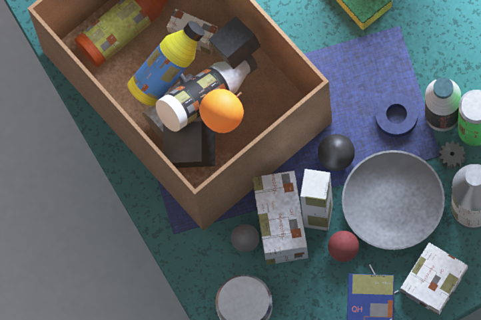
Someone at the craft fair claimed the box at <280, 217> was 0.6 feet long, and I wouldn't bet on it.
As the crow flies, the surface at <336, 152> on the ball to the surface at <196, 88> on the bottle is 0.8 feet.
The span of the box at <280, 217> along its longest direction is 0.4 feet.
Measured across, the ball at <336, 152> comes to 0.2 feet.
